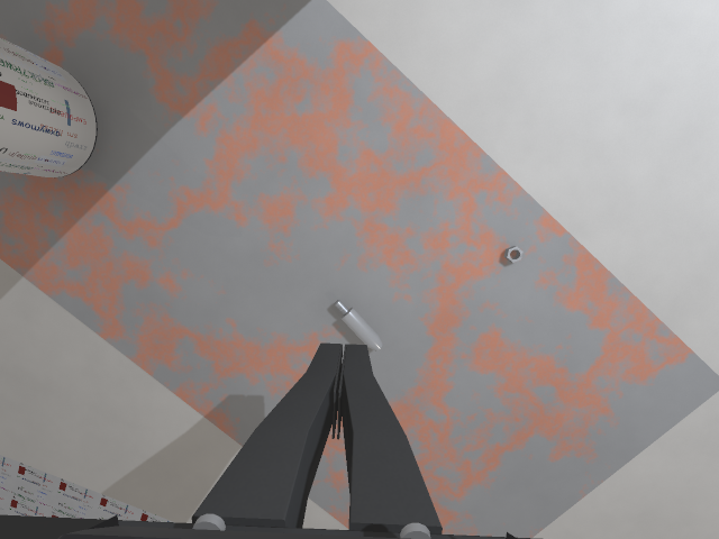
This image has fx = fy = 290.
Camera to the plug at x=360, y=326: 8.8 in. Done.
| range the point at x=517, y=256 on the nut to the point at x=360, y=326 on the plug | 5.2 in |
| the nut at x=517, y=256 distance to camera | 8.6 in |
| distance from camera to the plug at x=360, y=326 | 8.8 in |
